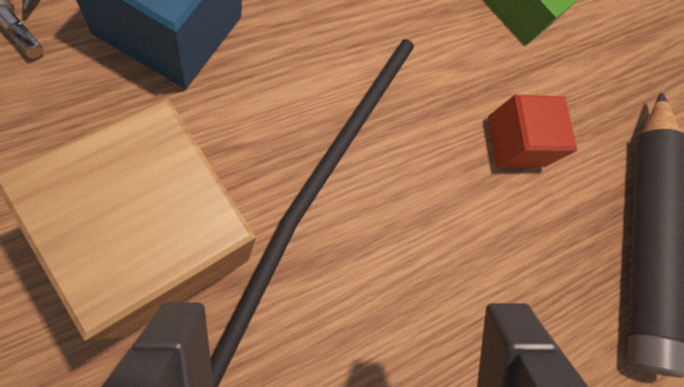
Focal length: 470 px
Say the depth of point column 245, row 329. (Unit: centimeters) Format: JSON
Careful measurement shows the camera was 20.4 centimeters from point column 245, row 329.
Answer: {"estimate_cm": 20.4}
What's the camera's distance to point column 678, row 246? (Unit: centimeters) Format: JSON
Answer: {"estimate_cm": 24.5}
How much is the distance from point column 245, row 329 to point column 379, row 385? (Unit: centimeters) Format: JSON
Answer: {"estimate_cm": 6.7}
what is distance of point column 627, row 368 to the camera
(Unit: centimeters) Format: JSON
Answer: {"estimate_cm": 24.7}
